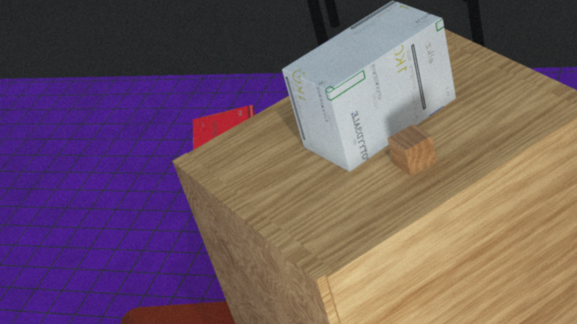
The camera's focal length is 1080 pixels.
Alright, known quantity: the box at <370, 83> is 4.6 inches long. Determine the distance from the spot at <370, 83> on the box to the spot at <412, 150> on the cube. 2.1 inches.
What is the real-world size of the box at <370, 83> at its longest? 4.6 inches.
